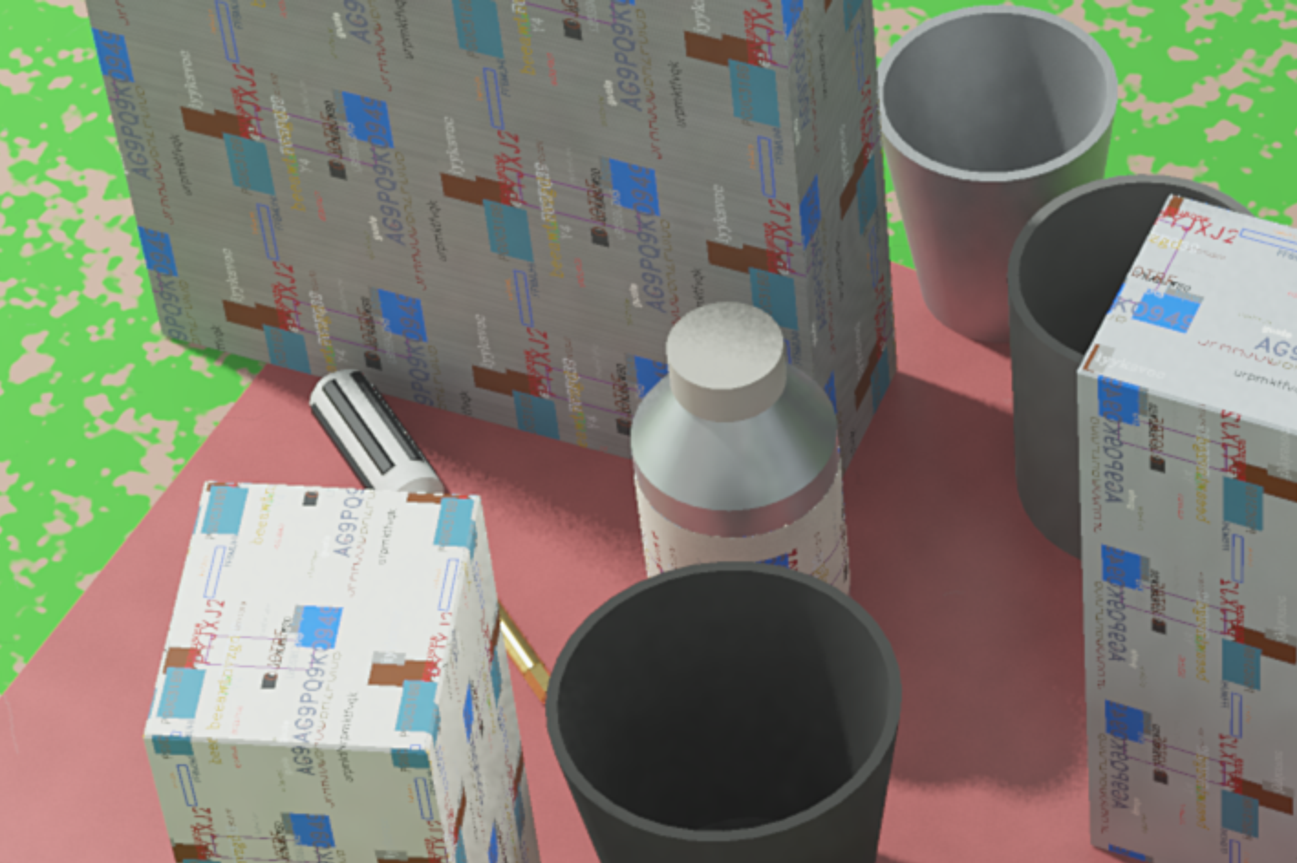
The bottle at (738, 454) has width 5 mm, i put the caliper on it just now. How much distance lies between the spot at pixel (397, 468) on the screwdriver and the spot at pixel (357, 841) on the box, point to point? Around 27 centimetres.
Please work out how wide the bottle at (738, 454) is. About 5 centimetres, going by the photo. Is 5 mm a typo?
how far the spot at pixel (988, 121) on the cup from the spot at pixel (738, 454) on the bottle Around 19 centimetres.
